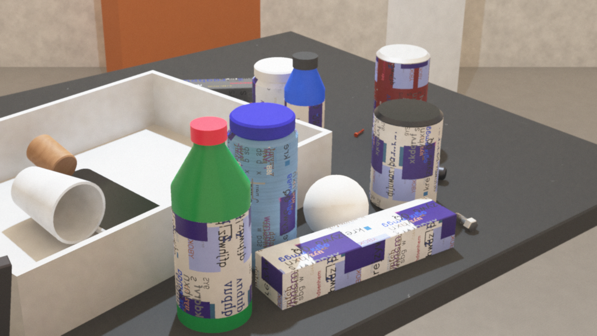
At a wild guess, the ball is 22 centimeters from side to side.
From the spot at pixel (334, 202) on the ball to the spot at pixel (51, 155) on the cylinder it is 33 centimeters.
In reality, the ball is 6 centimeters wide.
